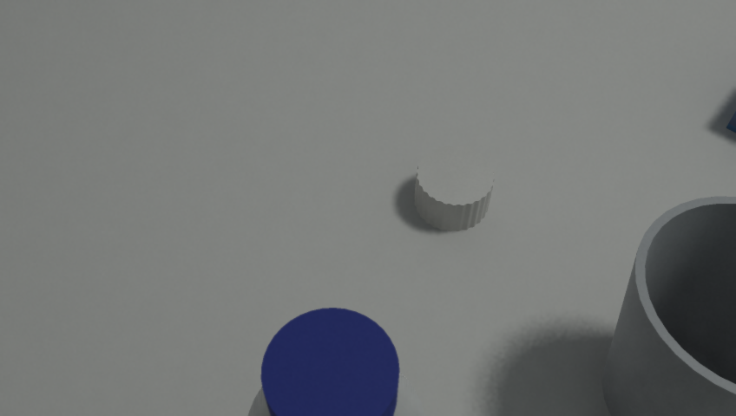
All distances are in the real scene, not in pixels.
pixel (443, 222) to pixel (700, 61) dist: 18.9 cm.
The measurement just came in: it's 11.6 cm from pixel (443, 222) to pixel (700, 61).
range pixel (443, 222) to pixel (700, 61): 11.6 cm.
